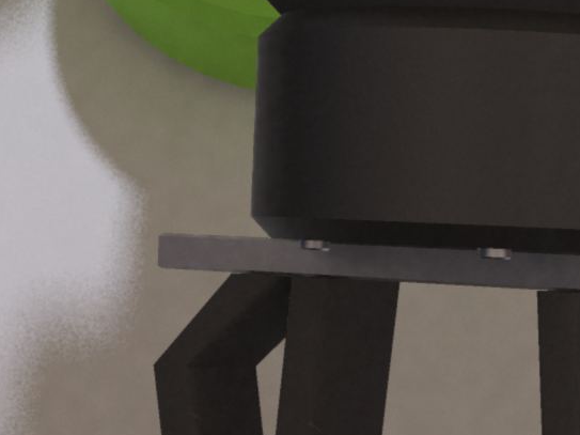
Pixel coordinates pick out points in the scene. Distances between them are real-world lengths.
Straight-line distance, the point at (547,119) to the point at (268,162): 1.8 inches.
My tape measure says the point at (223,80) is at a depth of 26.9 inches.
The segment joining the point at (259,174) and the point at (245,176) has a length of 10.9 inches.
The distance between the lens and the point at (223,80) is 26.9 inches.
